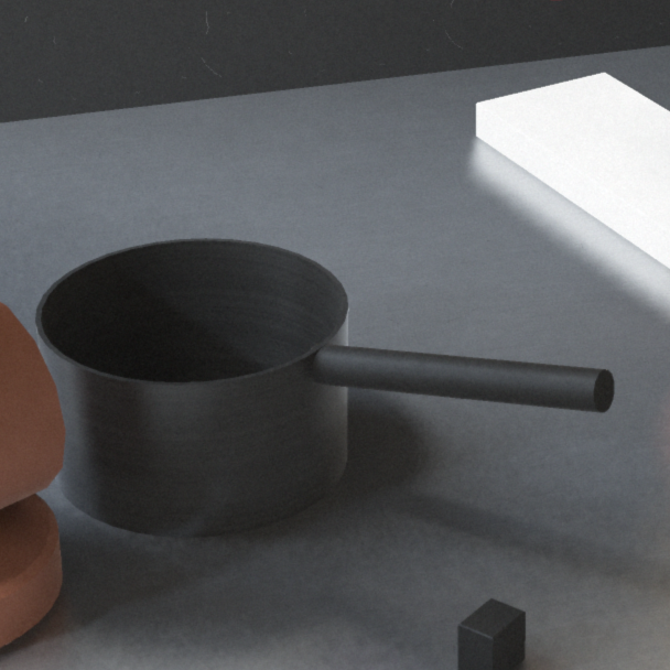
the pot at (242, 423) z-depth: 4.4 feet
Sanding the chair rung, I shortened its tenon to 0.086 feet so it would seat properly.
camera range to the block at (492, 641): 4 feet
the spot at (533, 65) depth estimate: 6.3 feet
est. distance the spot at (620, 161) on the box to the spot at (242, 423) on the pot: 1.6 feet
